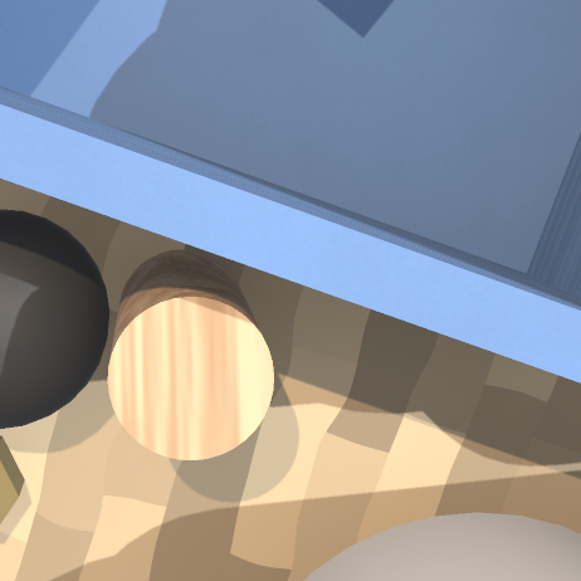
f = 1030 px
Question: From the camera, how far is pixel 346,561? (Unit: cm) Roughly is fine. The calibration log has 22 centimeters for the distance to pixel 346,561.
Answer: 22 centimeters

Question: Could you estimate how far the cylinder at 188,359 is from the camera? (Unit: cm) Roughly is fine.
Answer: About 16 centimeters

